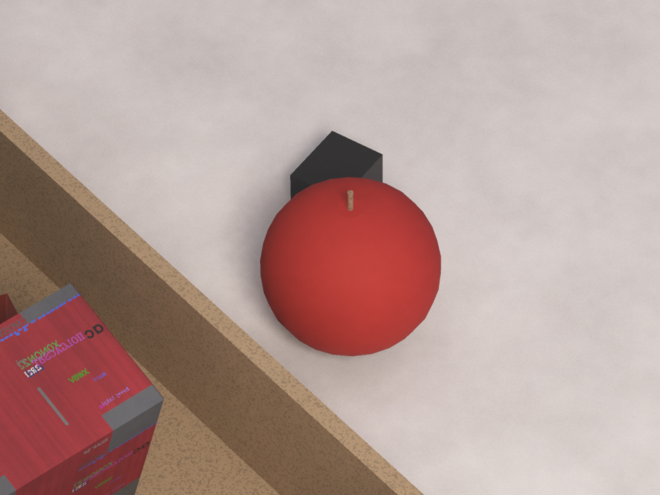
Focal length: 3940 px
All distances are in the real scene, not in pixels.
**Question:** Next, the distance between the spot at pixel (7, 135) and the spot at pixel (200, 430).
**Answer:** roughly 0.16m

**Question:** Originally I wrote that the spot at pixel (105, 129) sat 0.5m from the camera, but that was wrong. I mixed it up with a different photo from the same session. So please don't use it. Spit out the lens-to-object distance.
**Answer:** I'd estimate 1.85m.

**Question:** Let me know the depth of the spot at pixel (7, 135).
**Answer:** The depth is 1.74m.

